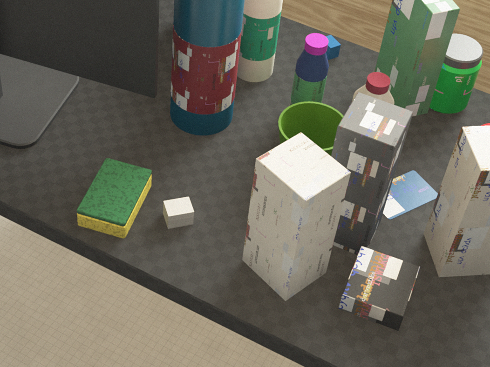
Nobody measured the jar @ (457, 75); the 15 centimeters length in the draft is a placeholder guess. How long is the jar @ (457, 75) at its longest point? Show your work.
Distance from the camera ≈ 128.1 cm
Edges: (446, 113), (470, 37)
Span in the image = √((470 - 446)² + (113 - 37)²) = 80 px
Focal length ≈ 910 px
Actual span = distance from the camera · span in the image / focal length = 128.1 · 80 / 910 = 11.3 cm
